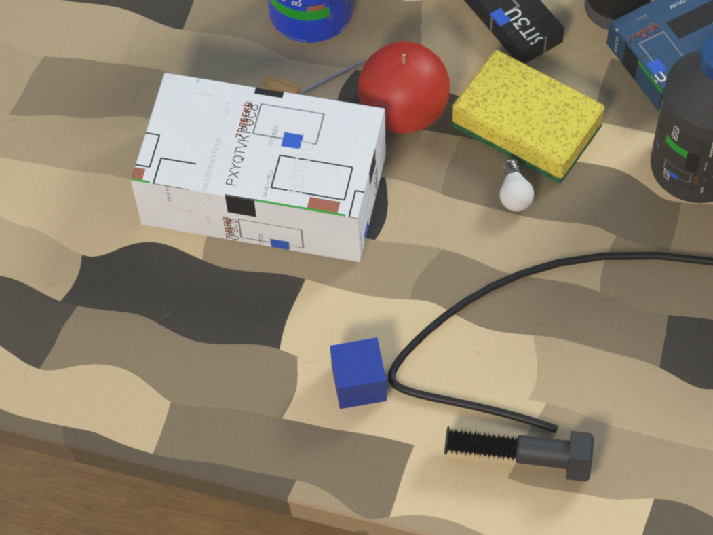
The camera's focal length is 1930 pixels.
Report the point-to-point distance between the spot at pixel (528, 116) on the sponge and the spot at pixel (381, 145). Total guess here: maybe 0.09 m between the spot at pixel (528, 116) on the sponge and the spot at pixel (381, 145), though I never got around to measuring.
roughly 0.11 m
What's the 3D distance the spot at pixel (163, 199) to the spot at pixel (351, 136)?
roughly 0.14 m
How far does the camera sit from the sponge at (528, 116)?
roughly 1.42 m
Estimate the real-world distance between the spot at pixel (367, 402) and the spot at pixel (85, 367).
roughly 0.2 m
